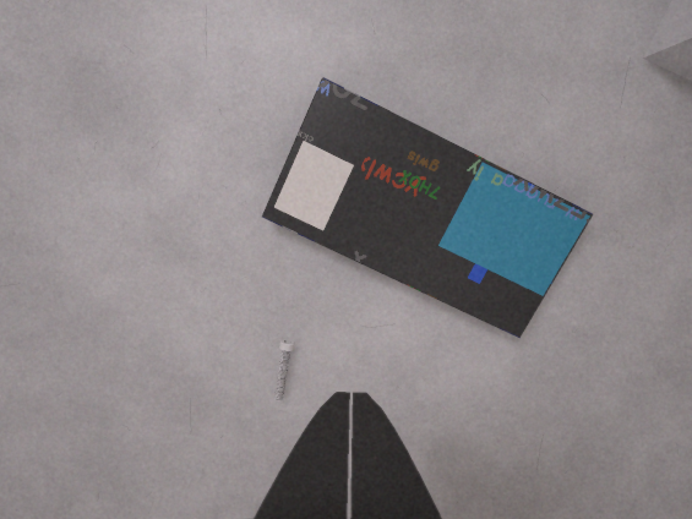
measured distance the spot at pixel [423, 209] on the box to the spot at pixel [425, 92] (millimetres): 70
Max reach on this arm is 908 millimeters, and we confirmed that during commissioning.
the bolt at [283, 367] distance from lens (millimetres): 264
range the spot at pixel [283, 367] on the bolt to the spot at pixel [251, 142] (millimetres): 143
